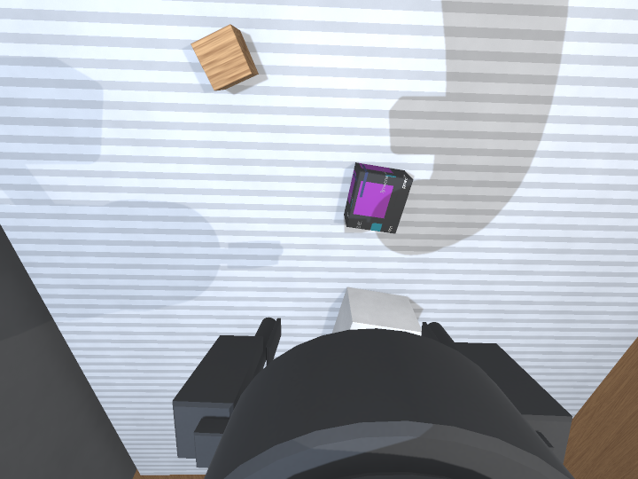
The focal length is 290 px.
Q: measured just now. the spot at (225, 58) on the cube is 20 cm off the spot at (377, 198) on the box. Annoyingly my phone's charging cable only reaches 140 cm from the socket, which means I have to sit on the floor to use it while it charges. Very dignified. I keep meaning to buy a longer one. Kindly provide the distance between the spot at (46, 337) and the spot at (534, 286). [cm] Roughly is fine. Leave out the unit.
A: 77
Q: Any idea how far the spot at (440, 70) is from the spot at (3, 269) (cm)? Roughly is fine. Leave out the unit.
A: 61
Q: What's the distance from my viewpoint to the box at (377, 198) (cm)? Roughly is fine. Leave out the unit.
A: 33
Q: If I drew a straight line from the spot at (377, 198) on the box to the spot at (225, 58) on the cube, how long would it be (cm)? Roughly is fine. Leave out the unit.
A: 20
